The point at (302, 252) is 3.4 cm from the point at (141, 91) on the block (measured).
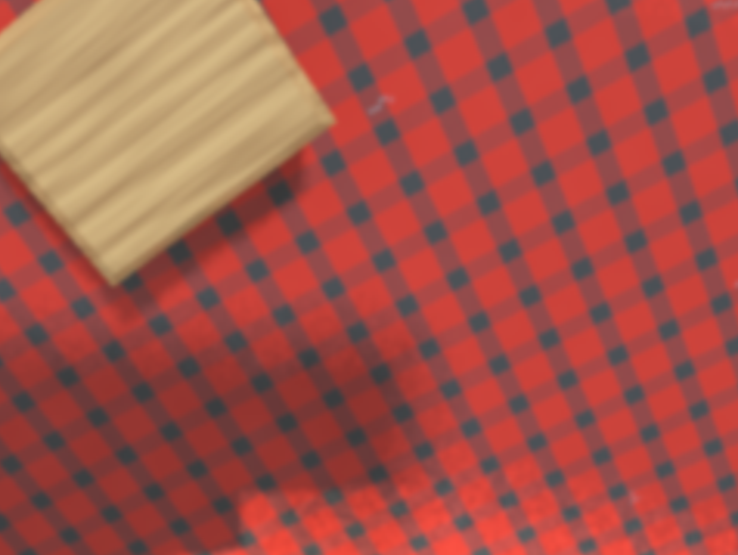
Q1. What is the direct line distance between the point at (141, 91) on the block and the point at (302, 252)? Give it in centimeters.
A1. 3.4 cm

